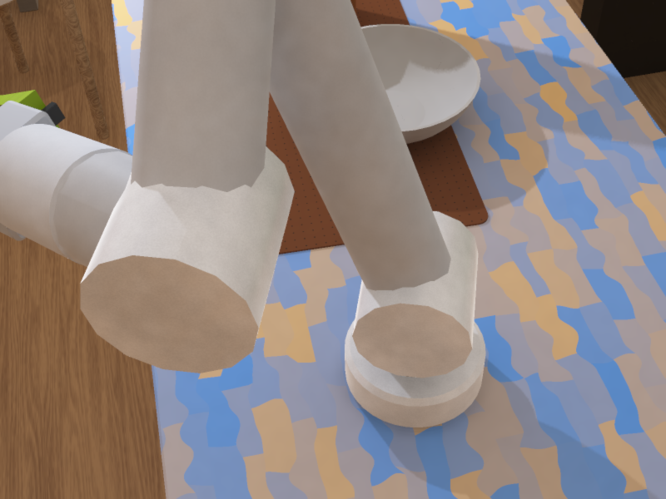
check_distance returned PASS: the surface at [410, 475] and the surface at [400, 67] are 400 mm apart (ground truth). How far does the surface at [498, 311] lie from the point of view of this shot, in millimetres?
659
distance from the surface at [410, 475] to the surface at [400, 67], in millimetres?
400
